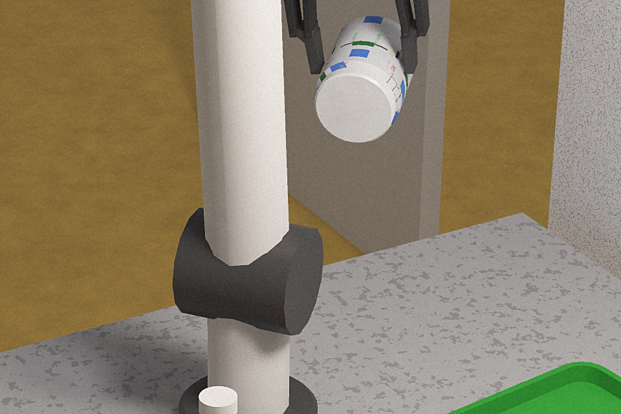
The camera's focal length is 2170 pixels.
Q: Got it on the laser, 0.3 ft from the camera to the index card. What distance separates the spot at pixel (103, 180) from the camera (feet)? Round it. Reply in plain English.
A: The distance between the lens and the spot at pixel (103, 180) is 15 ft.
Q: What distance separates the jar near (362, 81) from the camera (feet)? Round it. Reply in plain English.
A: Relative to the camera, the jar near (362, 81) sits at a depth of 7 ft.
